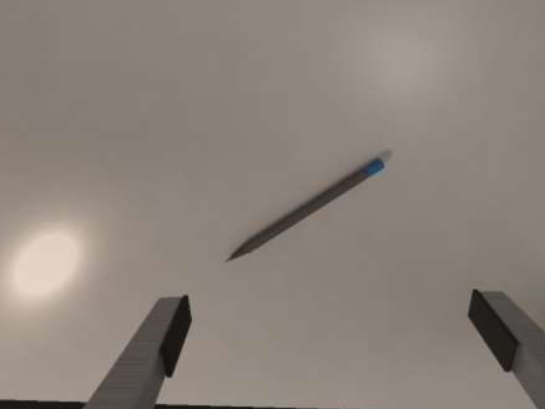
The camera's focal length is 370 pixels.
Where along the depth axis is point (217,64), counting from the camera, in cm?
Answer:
19 cm.
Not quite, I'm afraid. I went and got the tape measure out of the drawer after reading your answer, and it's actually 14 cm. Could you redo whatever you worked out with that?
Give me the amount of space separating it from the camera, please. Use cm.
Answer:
14 cm.
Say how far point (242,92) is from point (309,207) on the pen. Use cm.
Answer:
6 cm.
